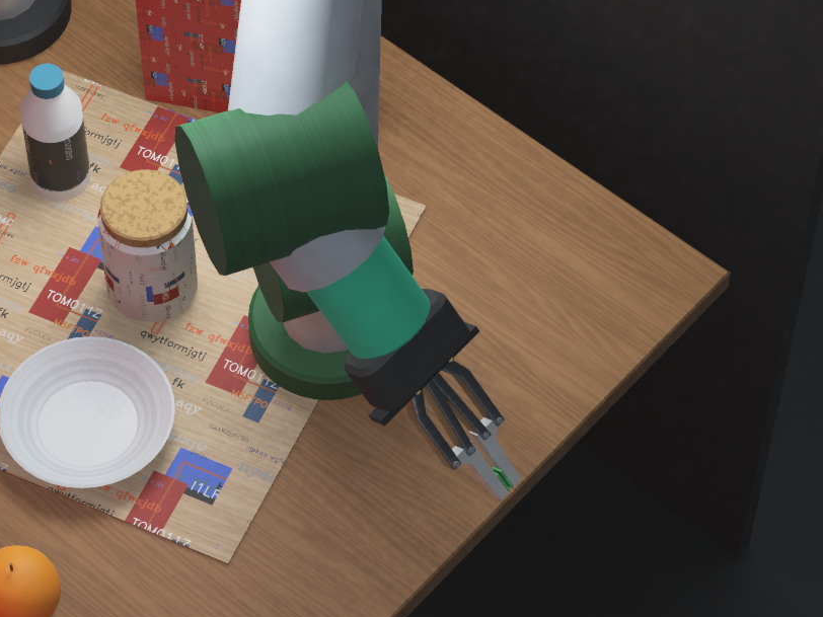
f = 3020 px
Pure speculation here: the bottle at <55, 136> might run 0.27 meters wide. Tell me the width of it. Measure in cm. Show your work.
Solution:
Depth ~ 271.2 cm
Endpoints: (24, 136), (84, 128)
Size in pixels = sqrt((84 - 24)**2 + (136 - 128)**2) = 61 px
True size = depth * size in pixels / focal length = 271.2 * 61 / 3020 = 5.5 cm
